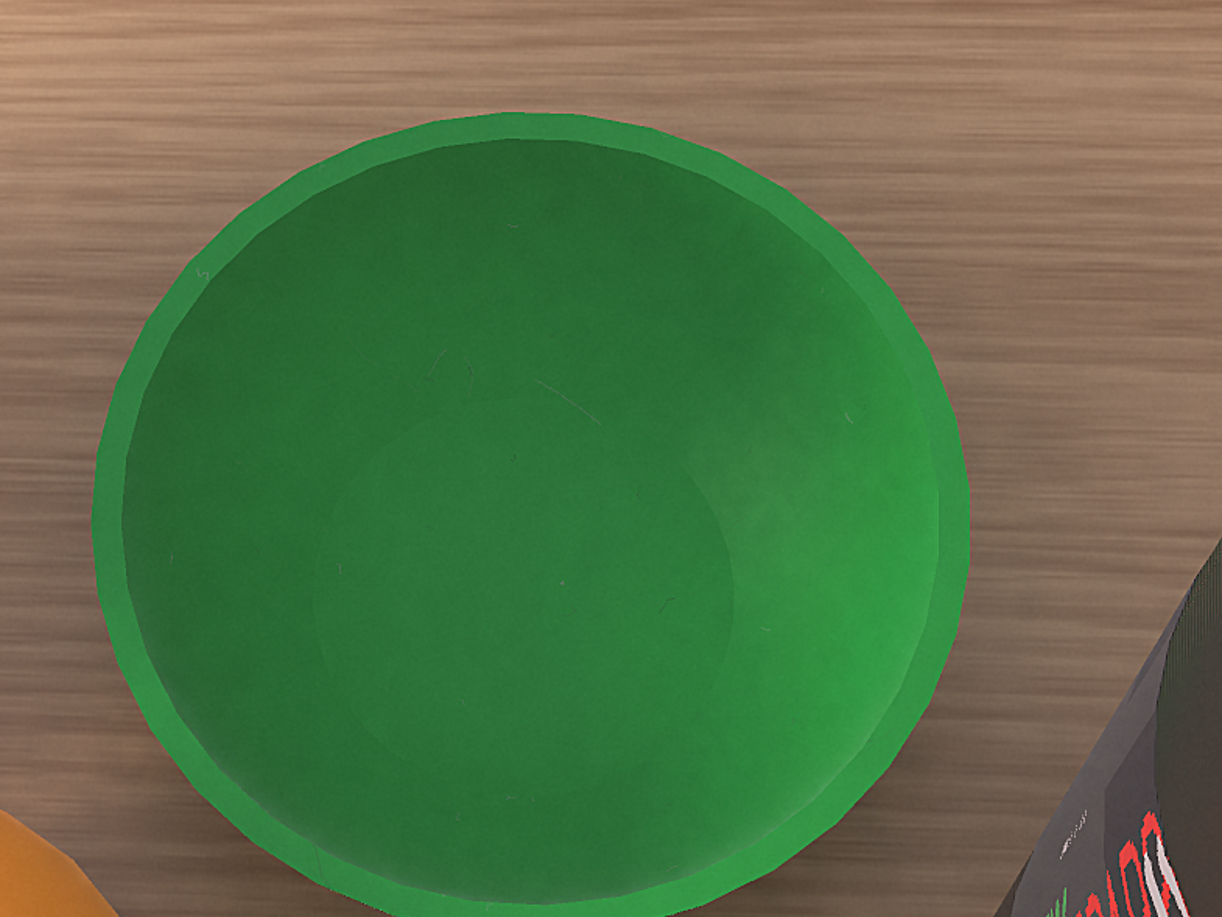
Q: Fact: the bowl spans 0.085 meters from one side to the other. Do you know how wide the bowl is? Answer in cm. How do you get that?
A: Actual span ~ 8.5 cm (from the question)
Answer: 8.5 cm
